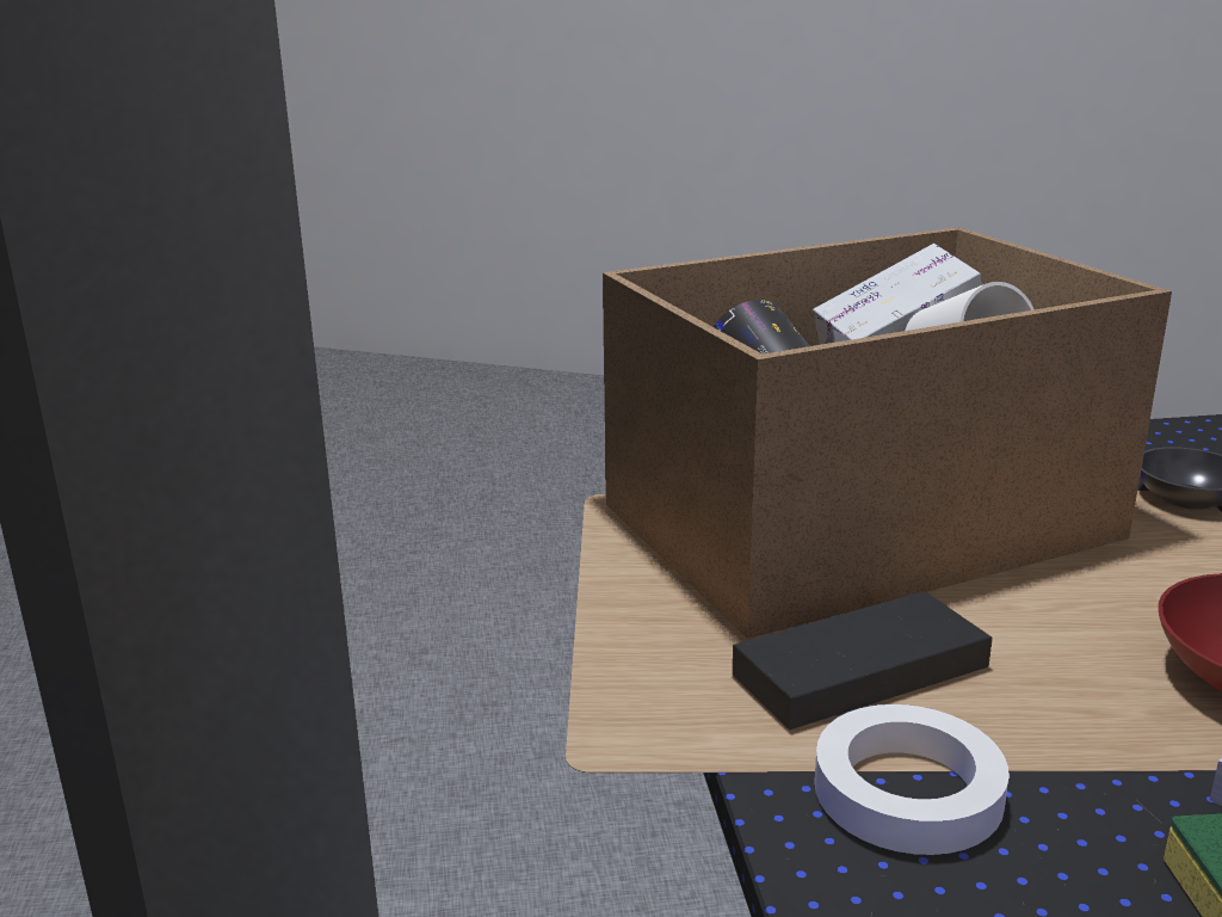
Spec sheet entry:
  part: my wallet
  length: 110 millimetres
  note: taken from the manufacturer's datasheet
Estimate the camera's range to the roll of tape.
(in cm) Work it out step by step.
True size ≈ 11.1 cm
Endpoints: (815, 765), (1007, 793)
Apparent size = √((1007 - 815)² + (793 - 765)²) = 194 px
Focal length ≈ 1220 px
Distance = focal length × true size / apparent size = 1220 × 11.1 / 194 = 69.8 cm
